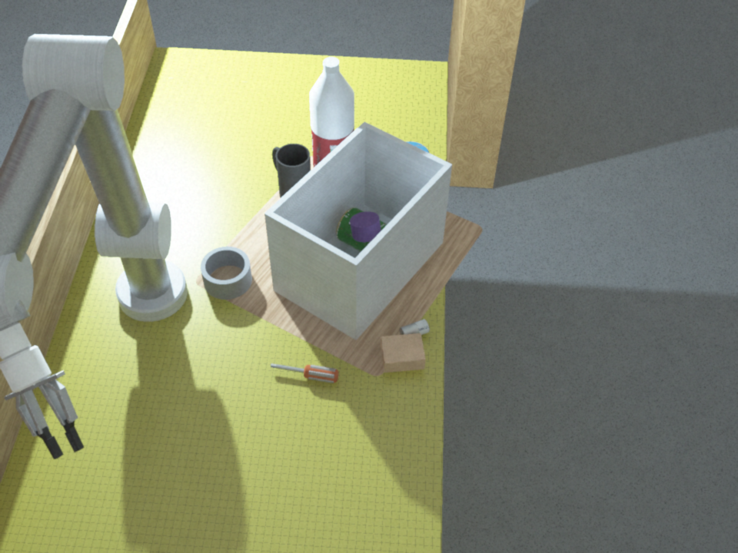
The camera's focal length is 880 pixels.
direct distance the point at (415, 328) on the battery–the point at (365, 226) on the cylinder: 0.2 m.
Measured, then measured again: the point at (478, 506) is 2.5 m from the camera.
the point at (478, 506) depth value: 2.5 m.
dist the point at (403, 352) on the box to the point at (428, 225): 0.3 m.
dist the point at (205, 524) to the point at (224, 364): 0.3 m.
